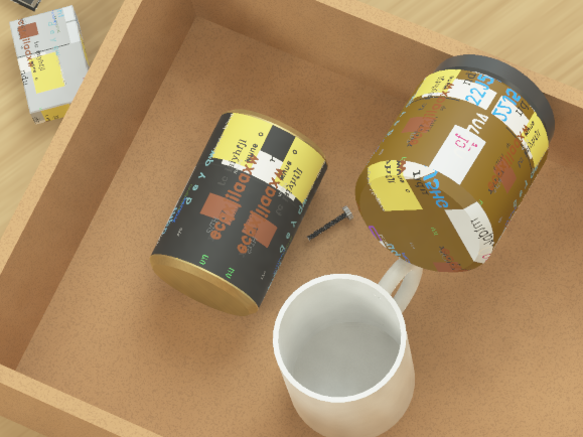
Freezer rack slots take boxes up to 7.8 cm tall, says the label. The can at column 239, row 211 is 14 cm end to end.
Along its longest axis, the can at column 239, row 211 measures 14 cm.
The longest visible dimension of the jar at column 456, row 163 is 15 cm.
